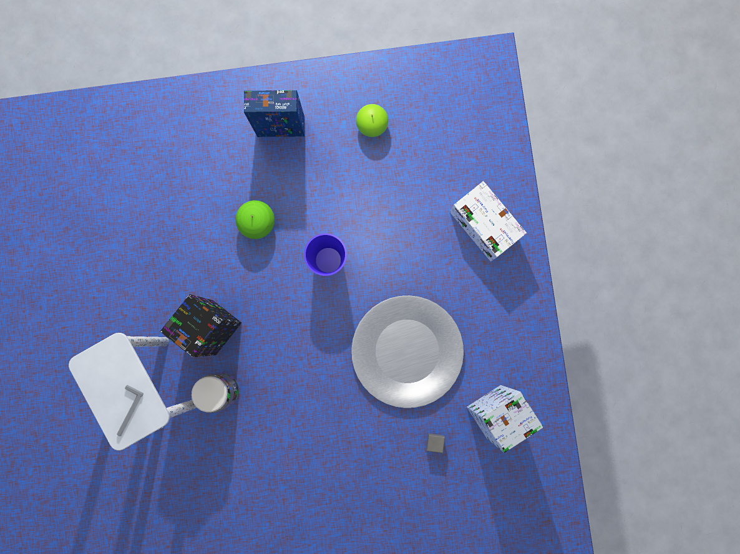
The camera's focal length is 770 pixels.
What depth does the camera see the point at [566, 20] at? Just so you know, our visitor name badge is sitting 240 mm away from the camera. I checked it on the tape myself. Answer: Somewhere near 2456 mm.
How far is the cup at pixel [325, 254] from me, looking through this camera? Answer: About 1474 mm from the camera.
